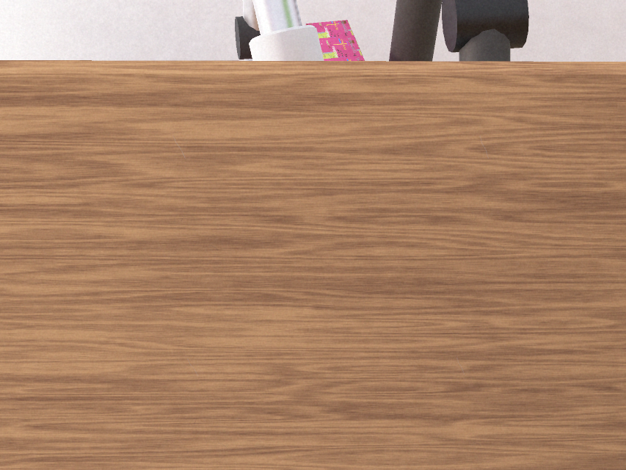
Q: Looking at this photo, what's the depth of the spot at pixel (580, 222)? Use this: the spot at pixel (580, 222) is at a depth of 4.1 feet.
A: 4.1 feet
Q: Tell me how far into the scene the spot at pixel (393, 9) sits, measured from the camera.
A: 7.5 feet
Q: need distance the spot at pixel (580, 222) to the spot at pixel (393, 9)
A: 3.7 feet
